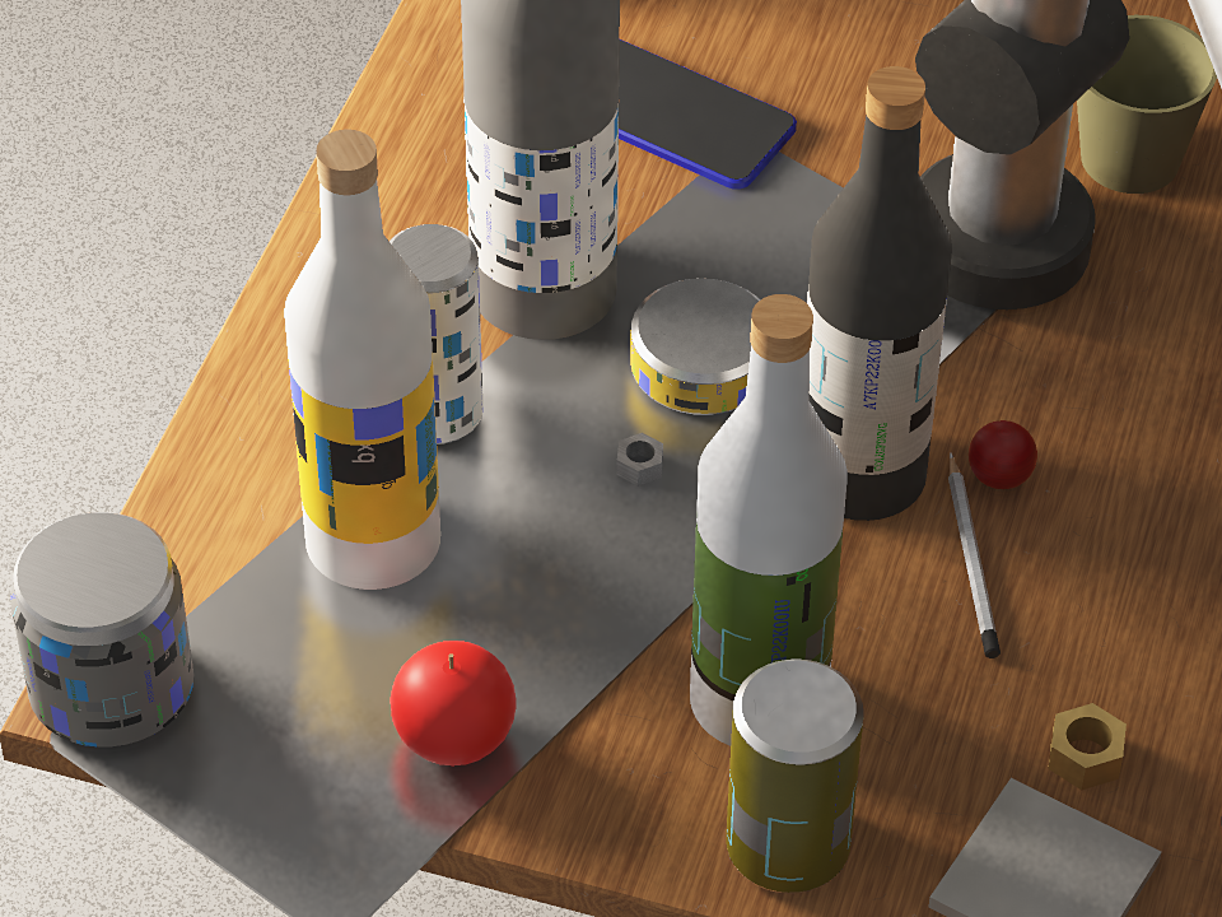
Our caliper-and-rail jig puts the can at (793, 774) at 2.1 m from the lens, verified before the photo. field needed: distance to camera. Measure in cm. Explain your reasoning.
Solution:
Depth ≈ 210.0 cm, as given
Answer: 210.0 cm
